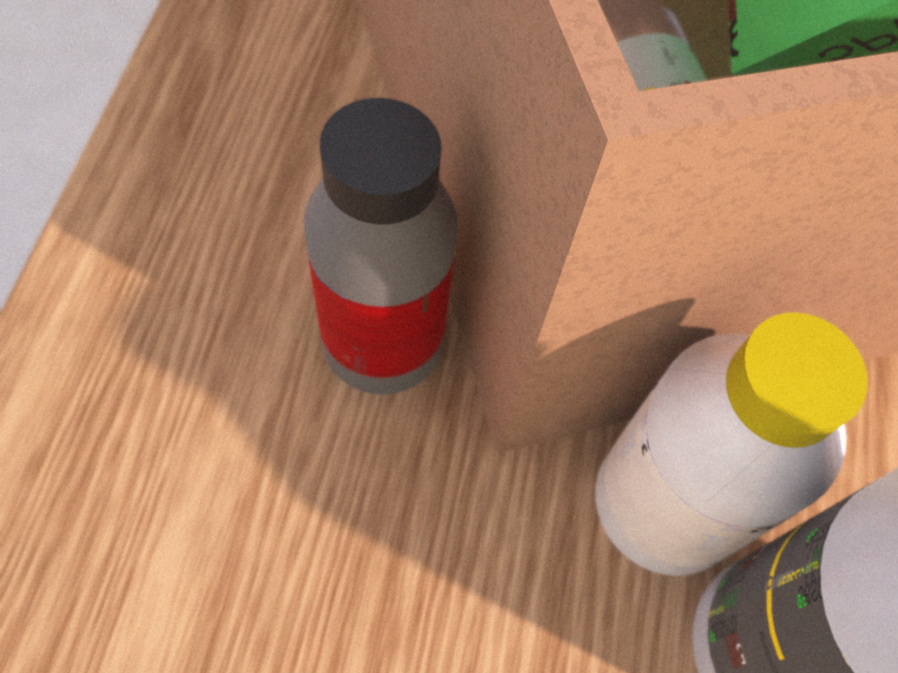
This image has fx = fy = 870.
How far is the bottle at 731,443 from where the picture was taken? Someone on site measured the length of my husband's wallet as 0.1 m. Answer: 0.216 m
